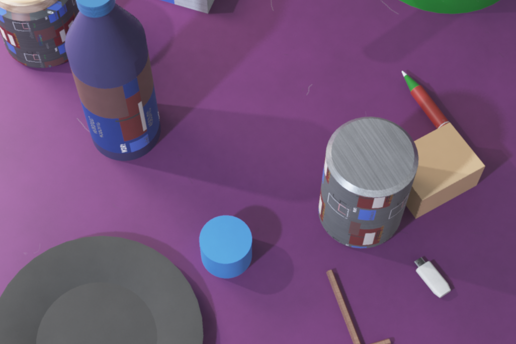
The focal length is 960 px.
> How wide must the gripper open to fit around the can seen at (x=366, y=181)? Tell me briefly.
The can seen at (x=366, y=181) has a width of 72 mm.
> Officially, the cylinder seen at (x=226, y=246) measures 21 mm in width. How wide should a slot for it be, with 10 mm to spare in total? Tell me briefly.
That comes to 31 mm.
